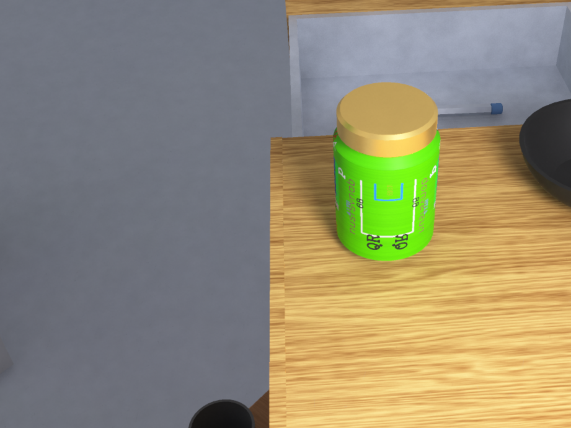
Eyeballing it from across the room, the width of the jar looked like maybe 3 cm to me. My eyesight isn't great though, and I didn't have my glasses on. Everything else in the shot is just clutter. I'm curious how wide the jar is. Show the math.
Depth ≈ 43.6 cm
Edges: (334, 171), (438, 171)
Span in pixels = 438 - 334 = 104 px
Focal length ≈ 770 px
Actual span = depth · span in pixels / focal length = 43.6 · 104 / 770 = 5.9 cm
